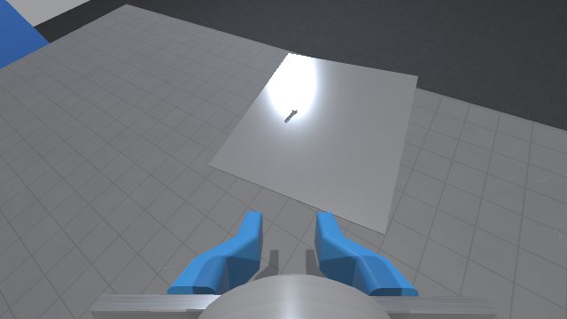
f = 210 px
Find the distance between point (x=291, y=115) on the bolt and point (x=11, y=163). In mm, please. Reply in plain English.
The 3D distance between point (x=291, y=115) on the bolt and point (x=11, y=163) comes to 515 mm.

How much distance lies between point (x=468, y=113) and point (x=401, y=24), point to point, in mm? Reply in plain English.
From point (x=468, y=113) to point (x=401, y=24) it is 2322 mm.

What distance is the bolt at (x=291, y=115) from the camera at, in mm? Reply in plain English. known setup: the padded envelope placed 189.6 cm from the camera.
The distance from the camera to the bolt at (x=291, y=115) is 375 mm.

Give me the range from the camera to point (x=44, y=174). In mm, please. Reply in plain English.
The depth of point (x=44, y=174) is 368 mm.

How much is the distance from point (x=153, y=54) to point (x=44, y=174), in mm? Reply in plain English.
As the crow flies, point (x=153, y=54) to point (x=44, y=174) is 353 mm.

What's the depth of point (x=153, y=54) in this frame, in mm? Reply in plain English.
Seen from the camera, point (x=153, y=54) lies at a depth of 546 mm.

